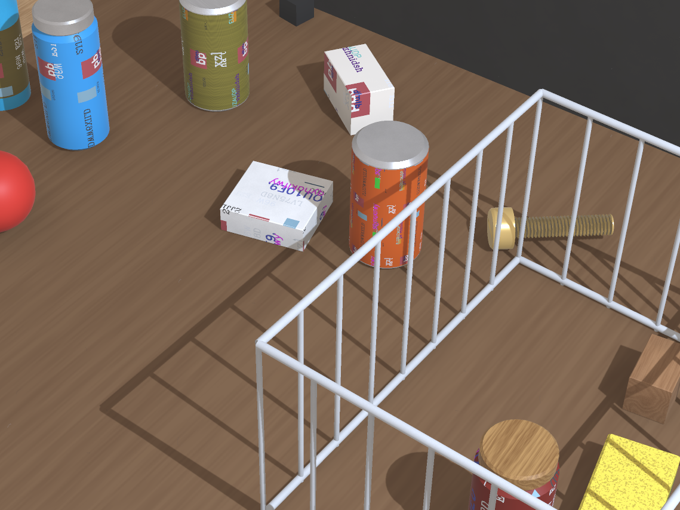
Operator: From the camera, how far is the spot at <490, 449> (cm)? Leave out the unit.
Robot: 99.3
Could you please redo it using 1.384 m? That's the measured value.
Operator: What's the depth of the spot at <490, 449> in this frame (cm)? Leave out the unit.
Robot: 138.4
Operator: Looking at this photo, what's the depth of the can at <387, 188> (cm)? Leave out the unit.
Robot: 169.8
